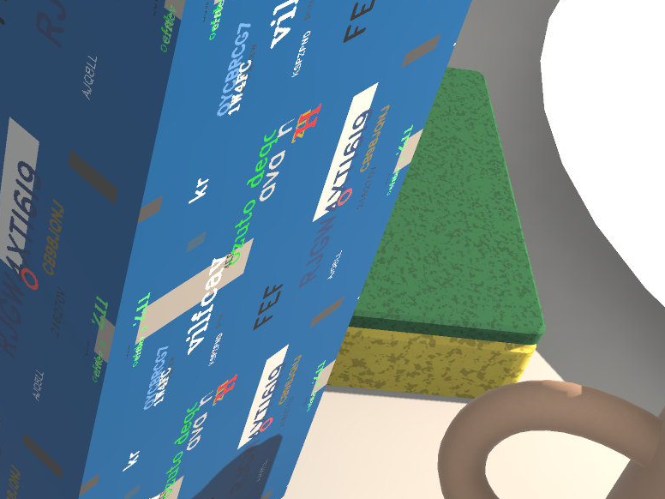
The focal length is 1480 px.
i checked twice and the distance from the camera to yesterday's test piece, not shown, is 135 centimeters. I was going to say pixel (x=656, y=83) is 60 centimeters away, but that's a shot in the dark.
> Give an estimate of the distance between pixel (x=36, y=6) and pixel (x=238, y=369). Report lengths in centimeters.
Around 9 centimeters
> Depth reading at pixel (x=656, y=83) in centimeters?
Around 47 centimeters
